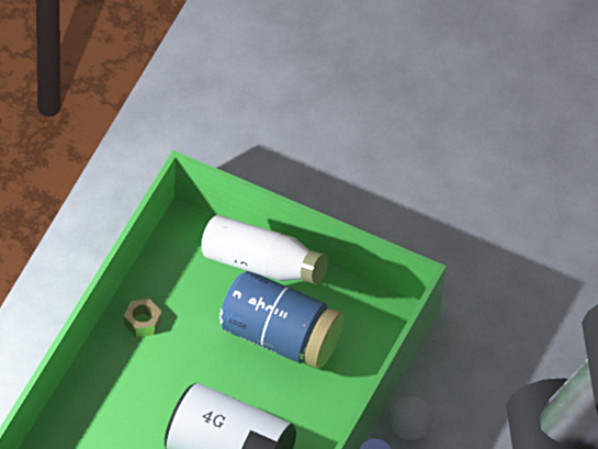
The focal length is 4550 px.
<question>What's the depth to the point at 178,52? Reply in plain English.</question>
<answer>It's 15.4 ft away.</answer>
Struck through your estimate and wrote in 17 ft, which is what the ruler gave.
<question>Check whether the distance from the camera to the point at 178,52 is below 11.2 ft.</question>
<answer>No.</answer>
